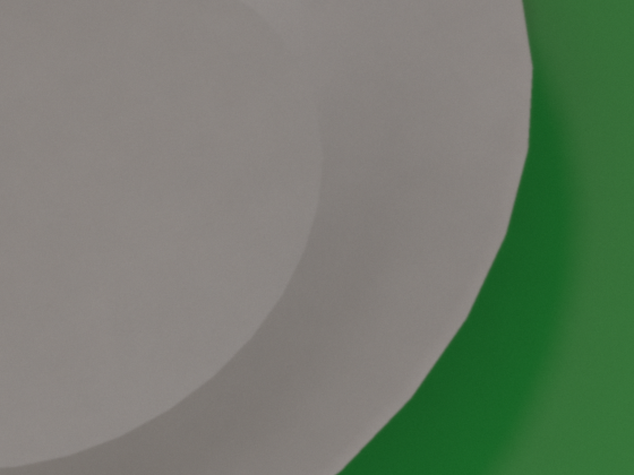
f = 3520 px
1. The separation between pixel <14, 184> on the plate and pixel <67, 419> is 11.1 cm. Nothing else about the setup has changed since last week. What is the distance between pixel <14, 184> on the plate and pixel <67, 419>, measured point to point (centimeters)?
11.1 cm
